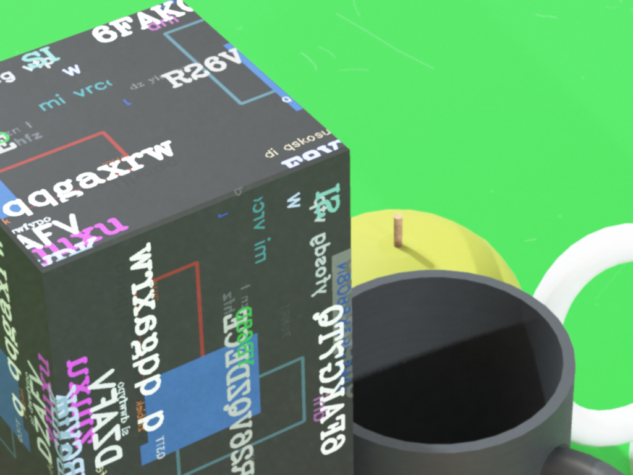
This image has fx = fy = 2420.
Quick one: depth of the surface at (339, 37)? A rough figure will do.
0.87 m
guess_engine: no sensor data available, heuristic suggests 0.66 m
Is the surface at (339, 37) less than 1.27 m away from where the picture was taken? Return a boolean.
true
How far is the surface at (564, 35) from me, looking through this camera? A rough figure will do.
0.87 m
